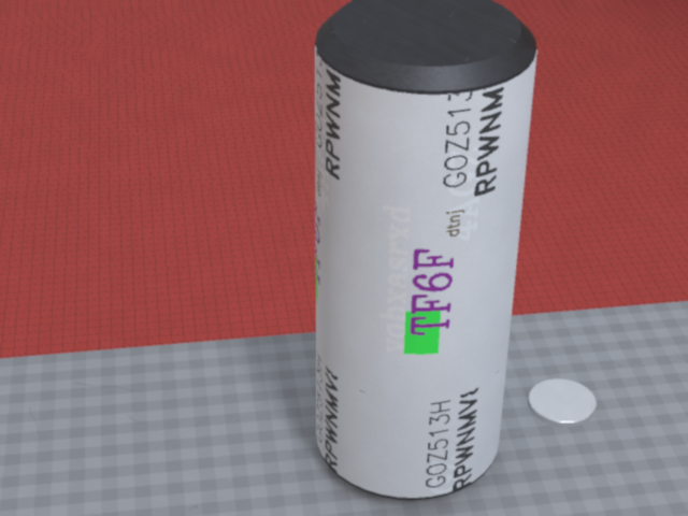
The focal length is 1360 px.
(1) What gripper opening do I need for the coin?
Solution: 2.1 cm
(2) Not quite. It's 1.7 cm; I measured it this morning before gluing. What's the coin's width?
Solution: 1.7 cm
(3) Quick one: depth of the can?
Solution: 26.9 cm
